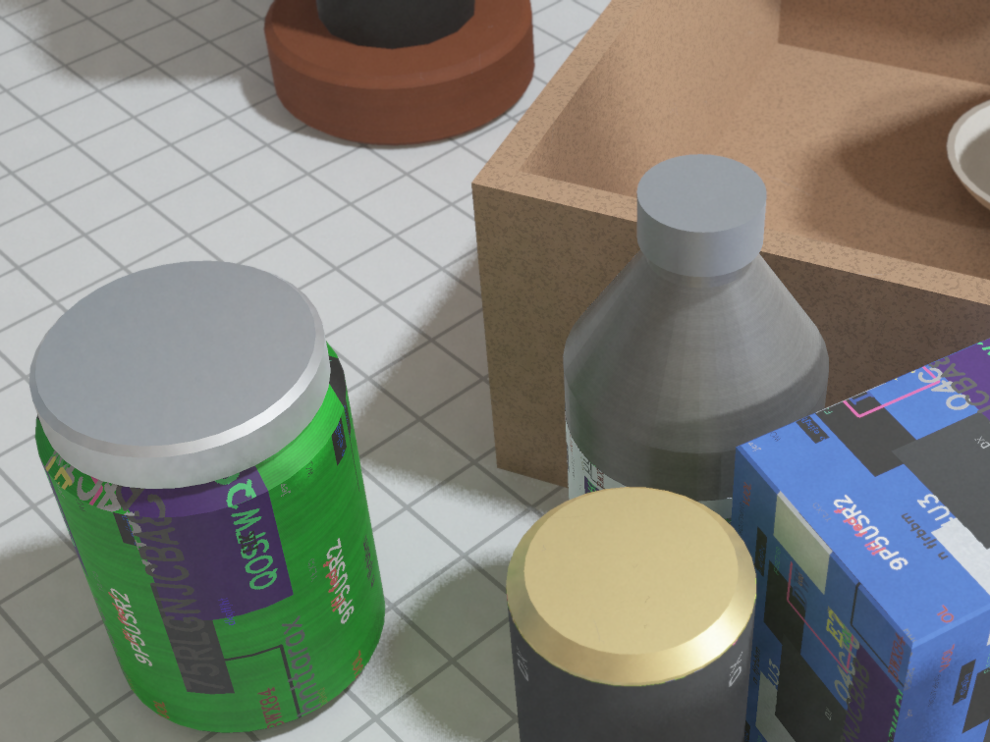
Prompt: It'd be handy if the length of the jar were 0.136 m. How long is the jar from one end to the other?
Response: around 0.135 m

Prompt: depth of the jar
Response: around 0.384 m

